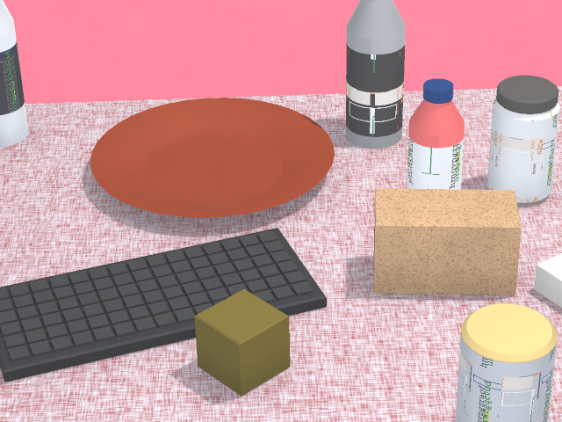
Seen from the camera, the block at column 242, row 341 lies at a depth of 45 in.
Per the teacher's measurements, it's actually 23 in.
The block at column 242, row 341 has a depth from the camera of 23 in.
